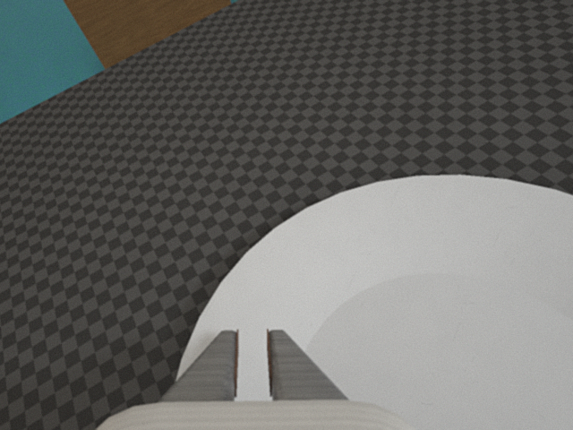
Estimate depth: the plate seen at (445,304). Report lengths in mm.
Approx. 204 mm.
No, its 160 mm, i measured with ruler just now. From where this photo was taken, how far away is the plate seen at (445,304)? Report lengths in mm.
160 mm.
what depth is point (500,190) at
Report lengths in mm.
Approx. 173 mm.
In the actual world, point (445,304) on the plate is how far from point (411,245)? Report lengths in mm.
Approx. 27 mm.
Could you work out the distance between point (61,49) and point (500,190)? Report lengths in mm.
Approx. 1871 mm.
